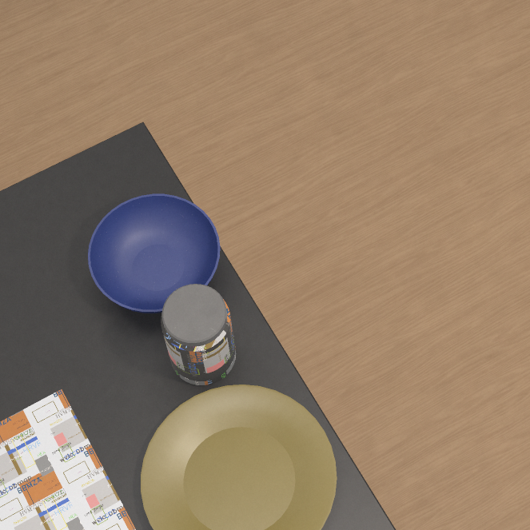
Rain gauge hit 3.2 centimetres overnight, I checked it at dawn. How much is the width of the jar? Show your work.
Depth ≈ 161.5 cm
Edge pixels: (166, 342), (231, 326)
Apparent span = sqrt((231 - 166)^2 + (342 - 326)^2) = 67 px
Focal length ≈ 1340 px
Actual span = depth * apparent span / focal length = 161.5 * 67 / 1340 = 8.1 cm
